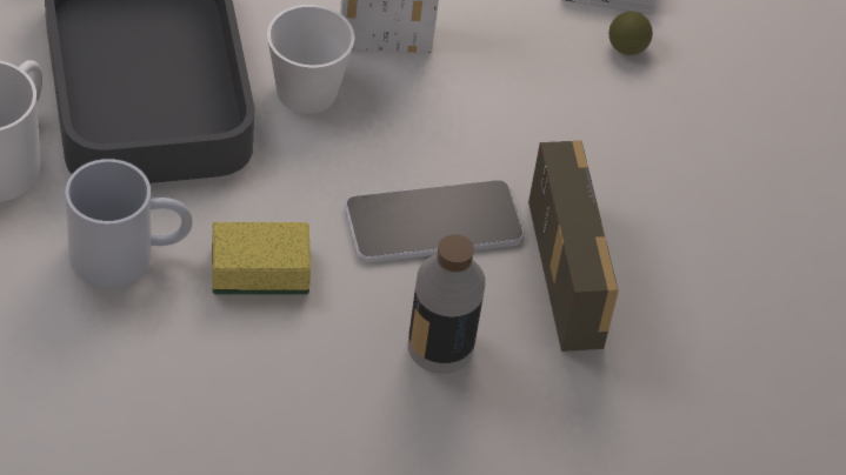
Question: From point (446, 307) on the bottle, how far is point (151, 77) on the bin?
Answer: It's about 0.44 m.

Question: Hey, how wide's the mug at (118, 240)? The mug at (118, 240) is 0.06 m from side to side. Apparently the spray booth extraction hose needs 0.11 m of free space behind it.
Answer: No need to estimate: it's 0.06 m.

